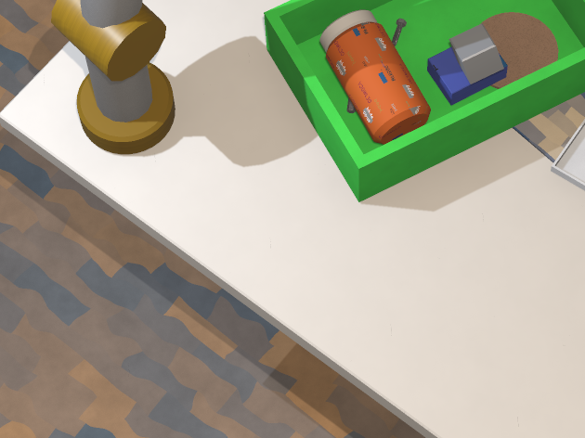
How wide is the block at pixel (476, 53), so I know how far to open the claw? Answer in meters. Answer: 0.04
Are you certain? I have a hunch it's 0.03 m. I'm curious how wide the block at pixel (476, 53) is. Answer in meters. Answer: 0.04
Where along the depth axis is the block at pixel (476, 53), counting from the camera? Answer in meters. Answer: 2
